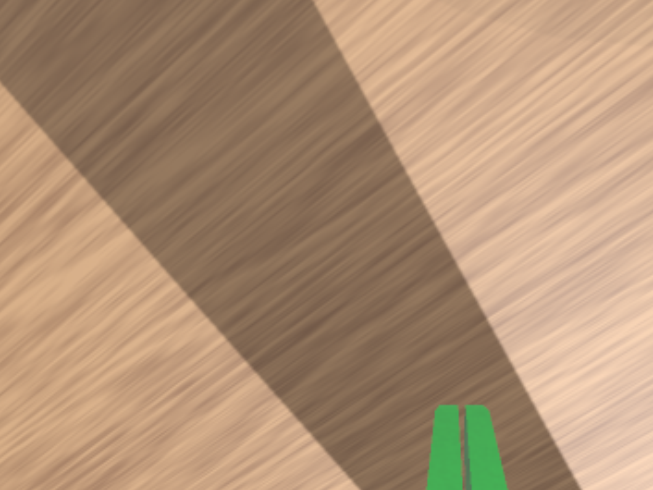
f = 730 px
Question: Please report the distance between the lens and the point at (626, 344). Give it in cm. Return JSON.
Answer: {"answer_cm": 18.3}

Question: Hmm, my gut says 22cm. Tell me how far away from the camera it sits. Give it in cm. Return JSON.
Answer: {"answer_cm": 18.3}

